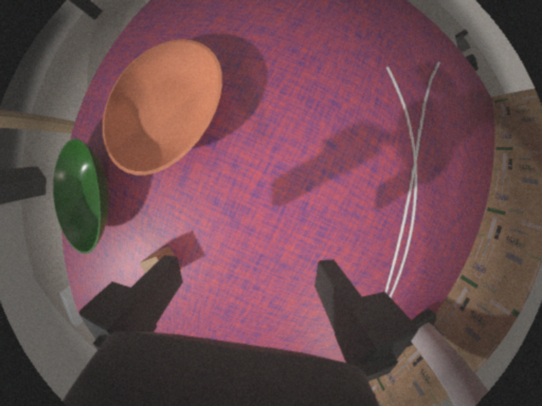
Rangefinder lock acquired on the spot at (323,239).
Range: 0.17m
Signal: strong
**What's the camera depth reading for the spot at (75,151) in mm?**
120 millimetres

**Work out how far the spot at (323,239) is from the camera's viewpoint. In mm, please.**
170 millimetres

